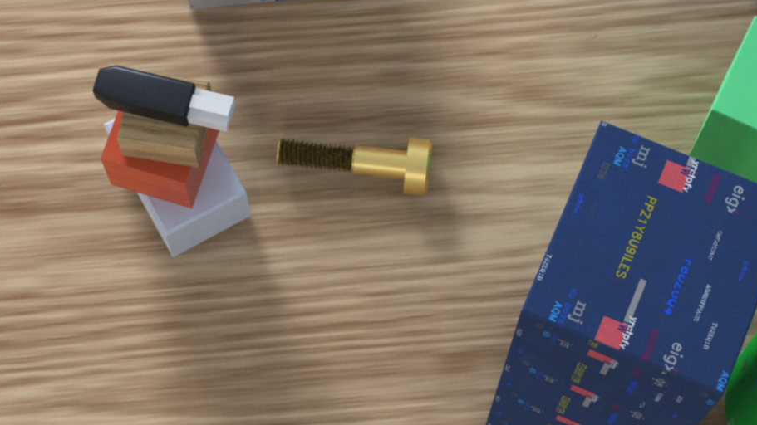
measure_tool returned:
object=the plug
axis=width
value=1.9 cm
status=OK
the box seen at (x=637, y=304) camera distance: 71.4 cm
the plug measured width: 1.9 cm
